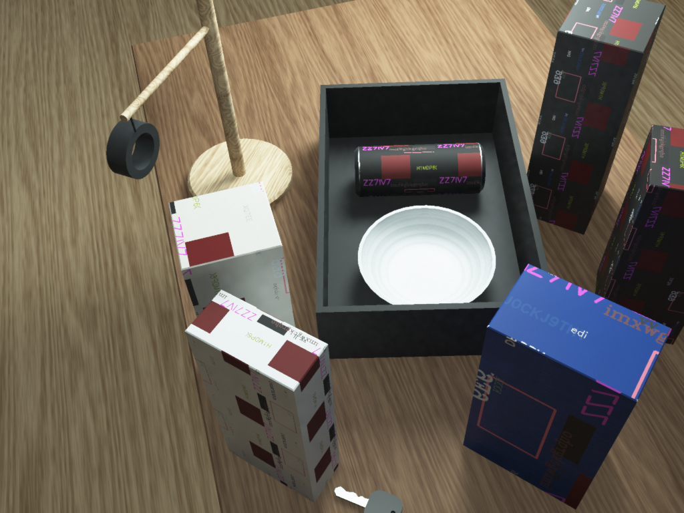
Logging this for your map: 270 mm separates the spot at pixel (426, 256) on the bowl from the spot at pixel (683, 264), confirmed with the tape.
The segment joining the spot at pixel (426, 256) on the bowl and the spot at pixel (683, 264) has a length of 270 mm.
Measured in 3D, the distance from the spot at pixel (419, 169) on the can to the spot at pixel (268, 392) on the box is 402 mm.
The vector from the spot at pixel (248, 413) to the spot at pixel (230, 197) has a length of 175 mm.
